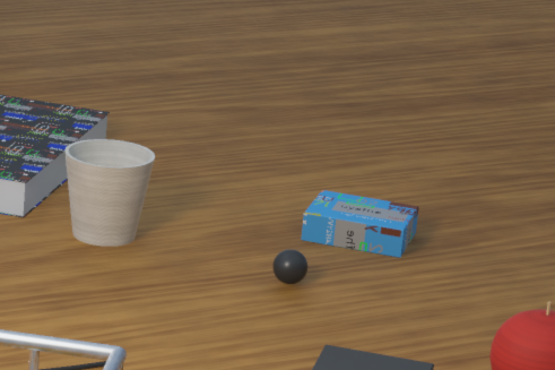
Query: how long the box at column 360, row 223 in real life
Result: About 0.1 m.
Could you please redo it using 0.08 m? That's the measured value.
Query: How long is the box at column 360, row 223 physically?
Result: 0.08 m.
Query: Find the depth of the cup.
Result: About 1.5 m.
